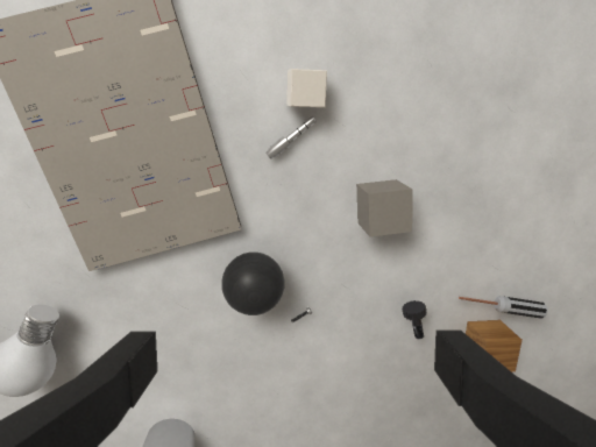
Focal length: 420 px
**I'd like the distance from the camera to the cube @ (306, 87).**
33.3 centimetres

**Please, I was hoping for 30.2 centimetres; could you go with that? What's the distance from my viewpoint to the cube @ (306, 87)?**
33.3 centimetres

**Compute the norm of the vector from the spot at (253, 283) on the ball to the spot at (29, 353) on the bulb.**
20.1 centimetres

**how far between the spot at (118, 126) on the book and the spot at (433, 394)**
43.3 centimetres

